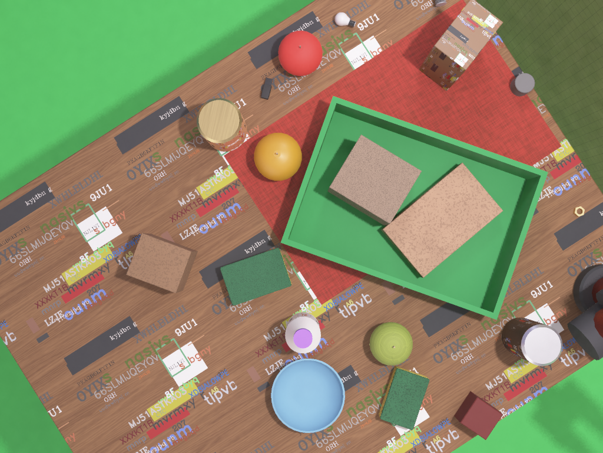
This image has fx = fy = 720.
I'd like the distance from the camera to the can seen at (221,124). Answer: 116.3 centimetres
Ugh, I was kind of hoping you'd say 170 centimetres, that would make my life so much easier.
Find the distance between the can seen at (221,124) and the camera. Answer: 116.3 centimetres
